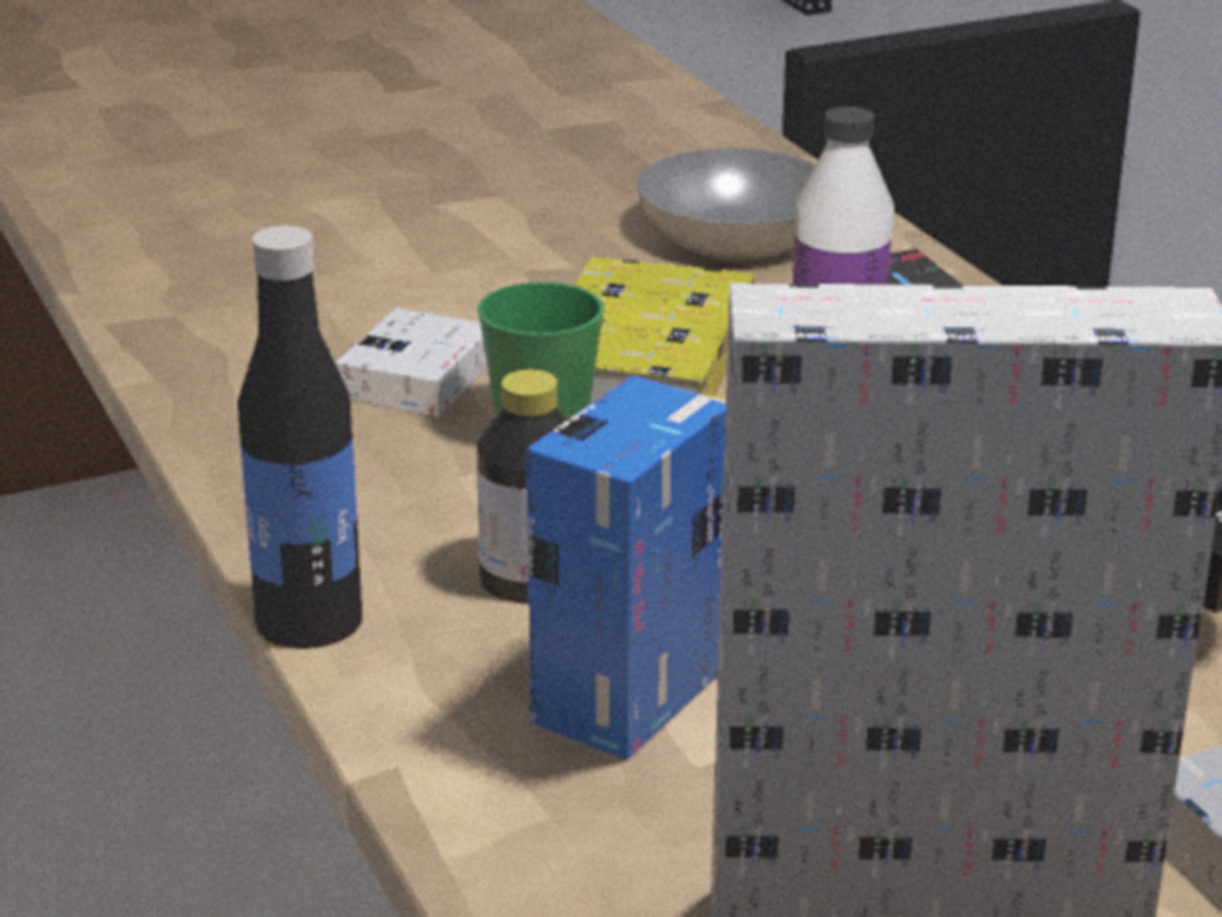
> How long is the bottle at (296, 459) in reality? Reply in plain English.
The span of the bottle at (296, 459) along its longest direction is 236 mm.
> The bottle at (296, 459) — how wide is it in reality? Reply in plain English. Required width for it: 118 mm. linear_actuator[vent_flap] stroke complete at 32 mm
For the bottle at (296, 459), the width is 58 mm.
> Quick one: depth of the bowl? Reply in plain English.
The z-distance from the camera to the bowl is 1789 mm.
